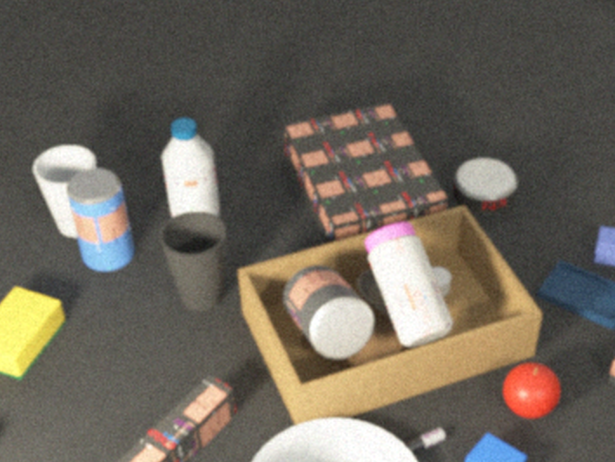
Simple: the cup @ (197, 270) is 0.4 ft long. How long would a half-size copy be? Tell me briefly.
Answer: It works out to 0.2 ft.
